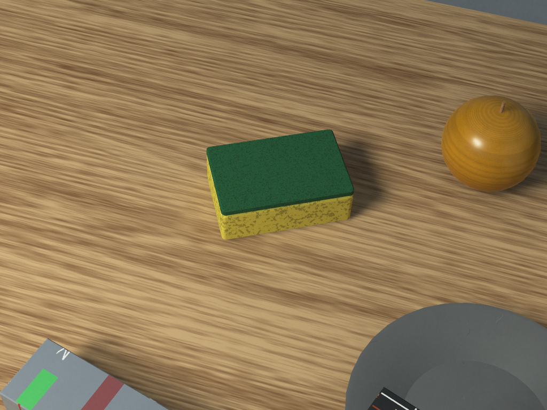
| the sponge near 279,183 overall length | 0.102 metres |
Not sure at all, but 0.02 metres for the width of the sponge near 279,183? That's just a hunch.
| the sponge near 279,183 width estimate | 0.072 metres |
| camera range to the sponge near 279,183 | 0.654 metres |
